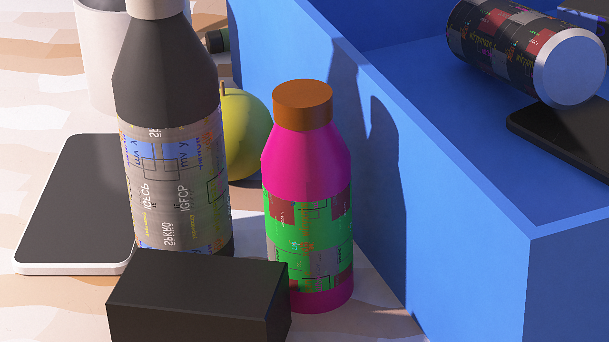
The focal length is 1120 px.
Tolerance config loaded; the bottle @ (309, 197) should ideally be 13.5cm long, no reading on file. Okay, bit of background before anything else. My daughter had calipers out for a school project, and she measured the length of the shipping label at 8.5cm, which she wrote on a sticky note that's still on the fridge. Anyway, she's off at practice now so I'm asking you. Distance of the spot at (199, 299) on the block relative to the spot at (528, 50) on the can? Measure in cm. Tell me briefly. 28.5cm or so.
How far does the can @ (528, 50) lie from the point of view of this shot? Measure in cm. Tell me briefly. 70.6cm from the camera.
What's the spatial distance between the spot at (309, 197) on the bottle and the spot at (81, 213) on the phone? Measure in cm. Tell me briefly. About 18cm, straight-line.
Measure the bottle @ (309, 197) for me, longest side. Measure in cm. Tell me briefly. Around 12.8cm long.
